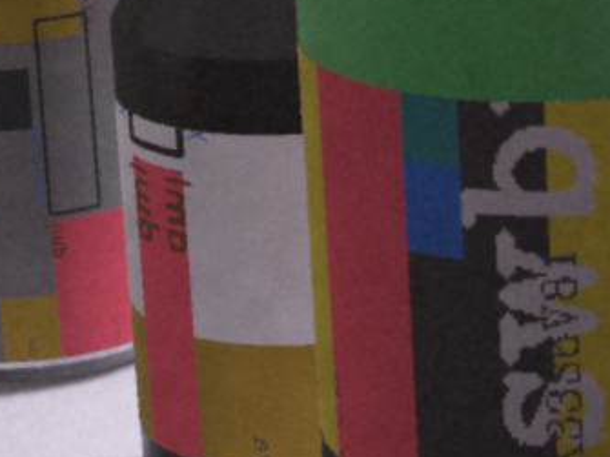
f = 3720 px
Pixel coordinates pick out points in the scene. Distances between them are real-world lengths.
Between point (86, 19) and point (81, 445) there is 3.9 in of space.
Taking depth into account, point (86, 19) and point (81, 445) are 3.9 in apart.
